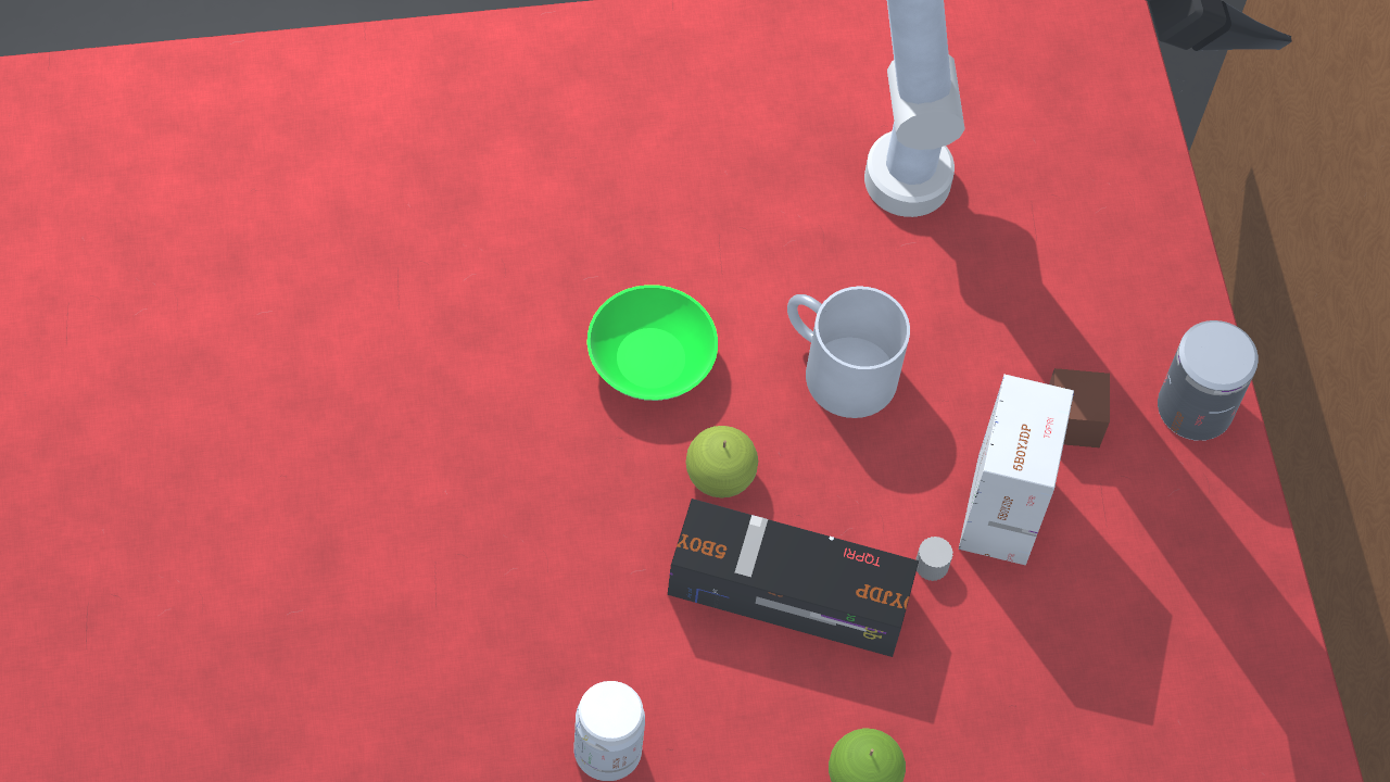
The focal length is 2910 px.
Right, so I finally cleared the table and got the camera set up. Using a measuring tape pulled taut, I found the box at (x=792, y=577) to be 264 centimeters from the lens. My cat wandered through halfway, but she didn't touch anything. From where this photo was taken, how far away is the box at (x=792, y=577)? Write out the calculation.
Depth ≈ 264.0 cm (as stated)
There's nothing to calculate: the depth is 264.0 cm.
